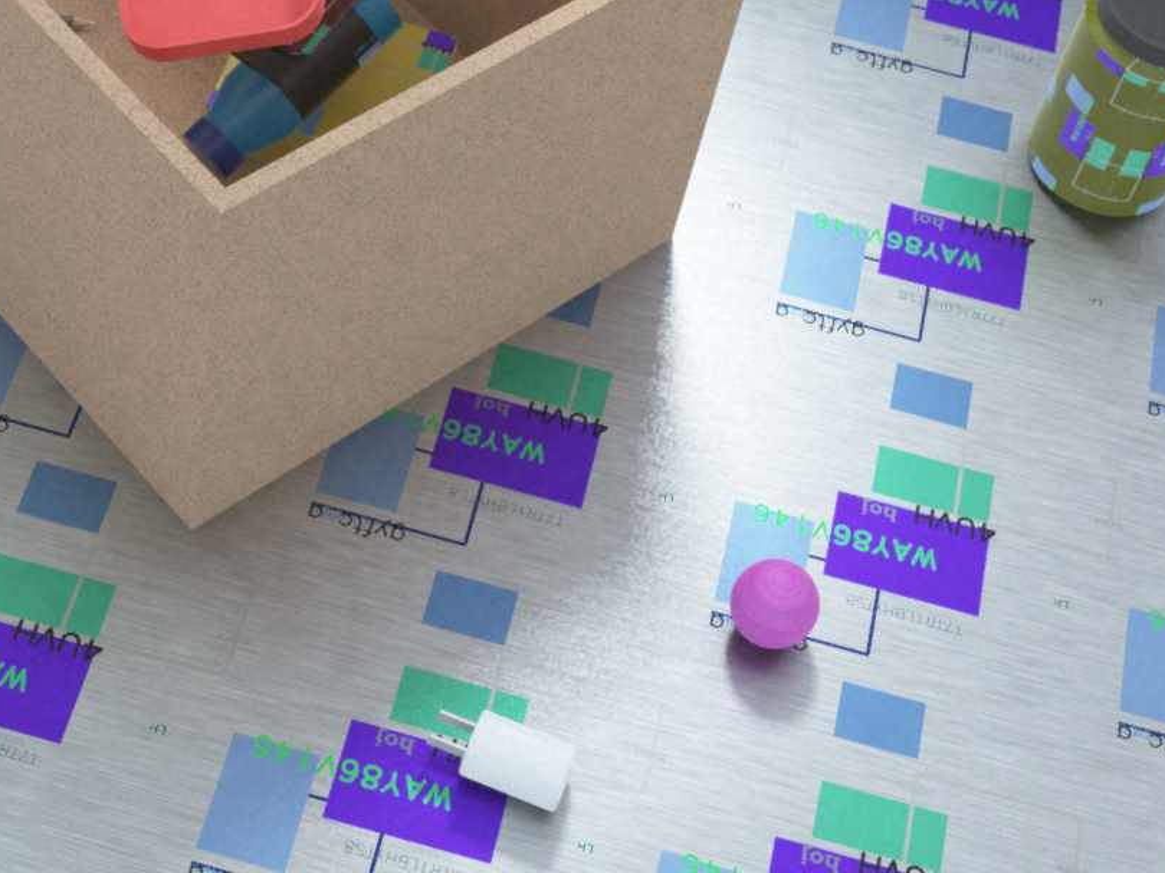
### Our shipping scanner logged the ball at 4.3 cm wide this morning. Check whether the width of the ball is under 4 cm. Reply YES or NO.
NO

